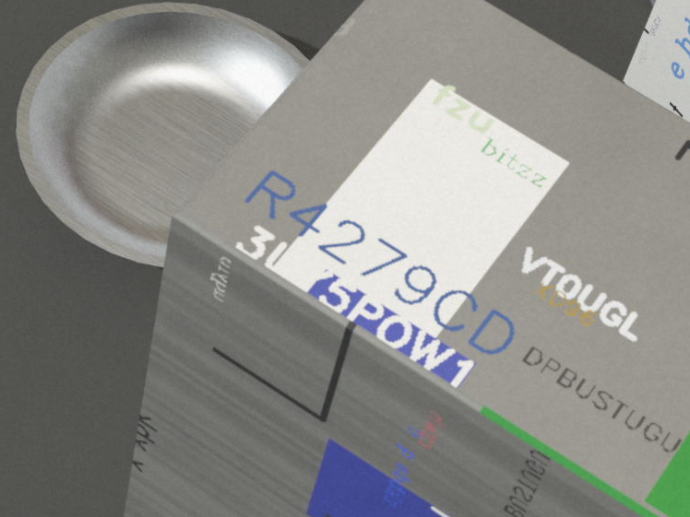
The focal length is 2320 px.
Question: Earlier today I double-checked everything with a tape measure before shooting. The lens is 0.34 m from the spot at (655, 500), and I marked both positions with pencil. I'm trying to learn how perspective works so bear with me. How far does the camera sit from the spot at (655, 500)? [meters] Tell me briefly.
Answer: Depth: 0.34 m.

